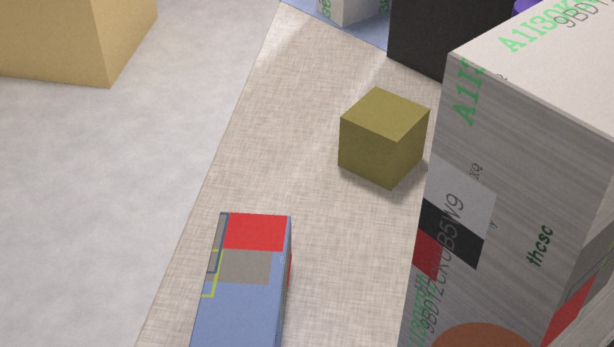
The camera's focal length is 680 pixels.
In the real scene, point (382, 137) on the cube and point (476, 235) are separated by 210 millimetres, point to point.
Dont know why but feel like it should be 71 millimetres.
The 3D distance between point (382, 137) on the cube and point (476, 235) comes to 210 millimetres.
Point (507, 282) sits 223 millimetres from the camera.
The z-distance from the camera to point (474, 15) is 489 millimetres.
